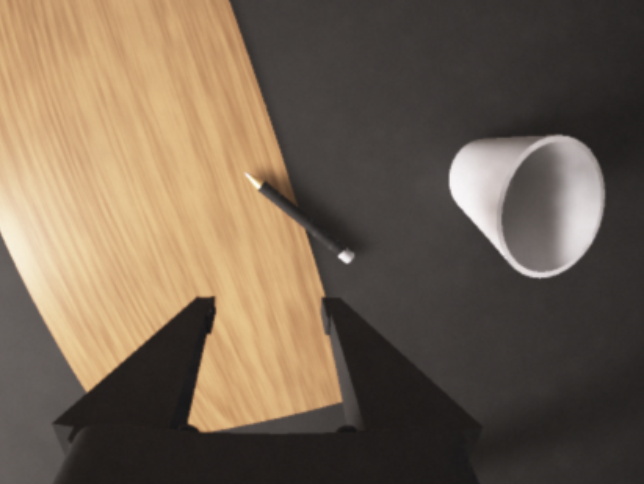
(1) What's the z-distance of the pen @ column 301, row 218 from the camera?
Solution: approx. 25.7 centimetres
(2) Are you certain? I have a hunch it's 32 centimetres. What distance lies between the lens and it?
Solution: approx. 25.7 centimetres
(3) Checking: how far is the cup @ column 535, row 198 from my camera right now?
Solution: approx. 25 centimetres
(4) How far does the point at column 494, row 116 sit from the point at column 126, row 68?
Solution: approx. 24.4 centimetres
